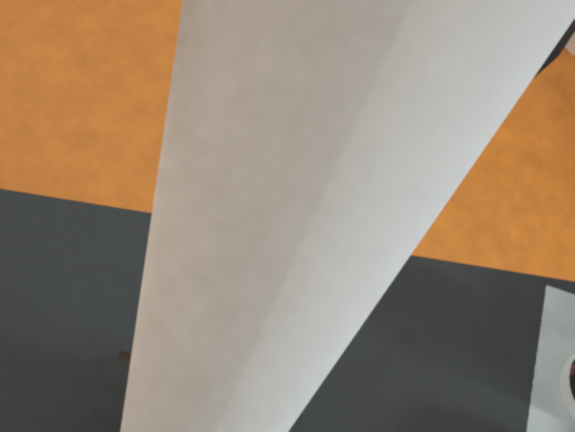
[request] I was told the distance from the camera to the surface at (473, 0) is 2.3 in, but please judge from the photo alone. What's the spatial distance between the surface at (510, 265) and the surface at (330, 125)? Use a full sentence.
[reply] The direct distance between the surface at (510, 265) and the surface at (330, 125) works out to 66.3 in.
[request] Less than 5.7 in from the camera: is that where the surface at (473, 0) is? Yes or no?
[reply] yes
